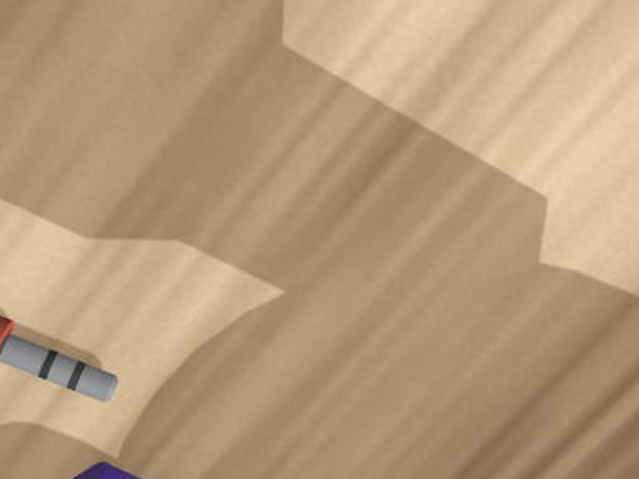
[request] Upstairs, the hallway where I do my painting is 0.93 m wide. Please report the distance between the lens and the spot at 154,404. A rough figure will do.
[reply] ~0.11 m.
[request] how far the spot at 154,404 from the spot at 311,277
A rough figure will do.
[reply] ~0.03 m.
